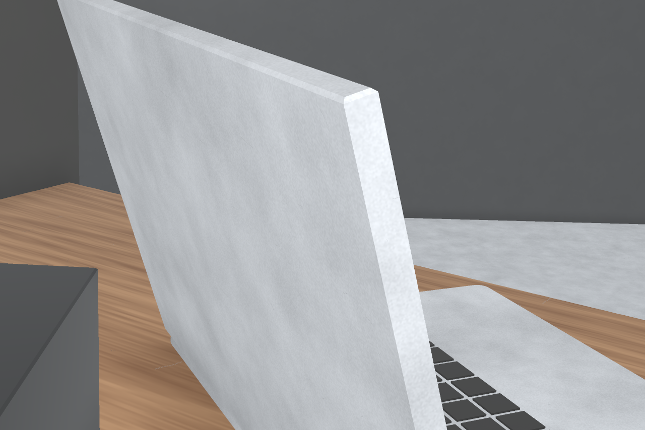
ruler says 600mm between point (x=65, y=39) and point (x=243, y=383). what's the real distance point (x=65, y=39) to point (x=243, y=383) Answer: 600mm
